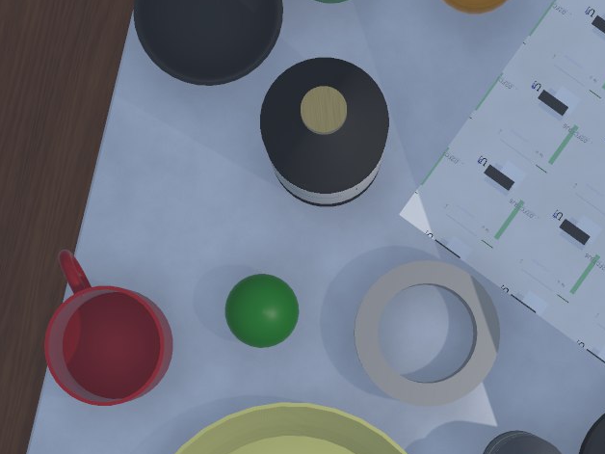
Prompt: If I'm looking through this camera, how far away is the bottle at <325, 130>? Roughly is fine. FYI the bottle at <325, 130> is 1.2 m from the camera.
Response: 1.2 m

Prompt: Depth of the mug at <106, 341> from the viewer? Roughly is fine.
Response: About 1.5 m

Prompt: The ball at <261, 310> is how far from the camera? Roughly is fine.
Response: About 1.4 m

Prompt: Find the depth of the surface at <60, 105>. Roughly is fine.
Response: About 2.2 m

